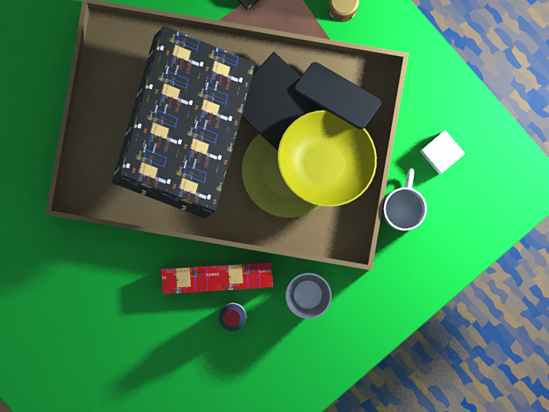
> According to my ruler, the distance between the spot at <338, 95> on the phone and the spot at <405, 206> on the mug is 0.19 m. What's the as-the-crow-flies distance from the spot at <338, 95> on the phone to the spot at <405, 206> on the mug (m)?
Straight line: 0.19 m.
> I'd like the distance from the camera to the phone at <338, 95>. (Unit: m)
The depth is 3.14 m.
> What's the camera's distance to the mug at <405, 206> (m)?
The camera is 3.18 m from the mug at <405, 206>.
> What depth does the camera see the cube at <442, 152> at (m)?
3.15 m.
